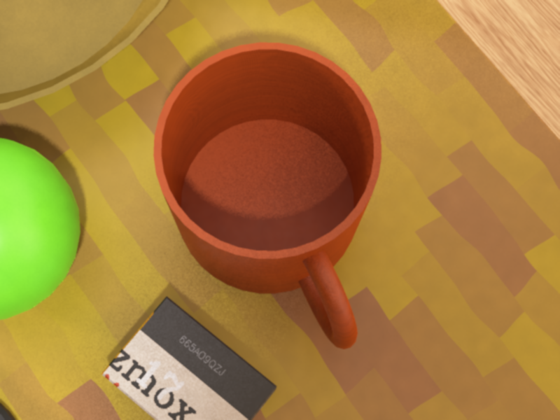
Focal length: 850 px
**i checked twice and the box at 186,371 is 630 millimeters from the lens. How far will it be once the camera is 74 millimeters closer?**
556 millimeters

